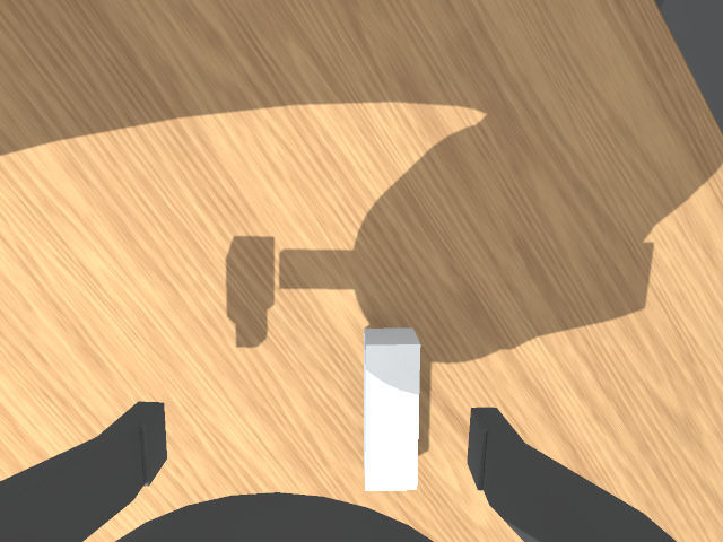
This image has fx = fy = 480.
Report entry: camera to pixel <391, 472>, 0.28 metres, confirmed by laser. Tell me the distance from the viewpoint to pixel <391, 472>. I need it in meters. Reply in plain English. In camera coordinates, pixel <391, 472> has a depth of 0.28 metres.
